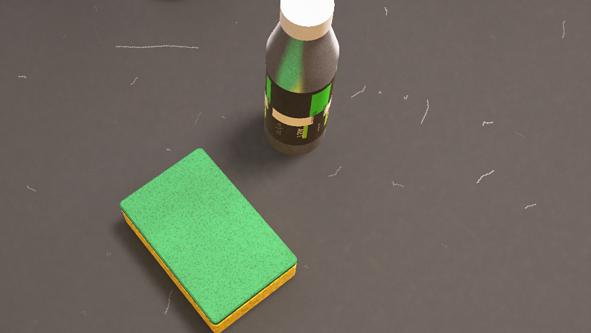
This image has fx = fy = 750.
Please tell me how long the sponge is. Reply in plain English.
It measures roughly 10.7 cm.

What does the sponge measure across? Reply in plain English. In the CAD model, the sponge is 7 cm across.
7 cm

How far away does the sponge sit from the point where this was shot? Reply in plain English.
The depth is 48.4 cm.

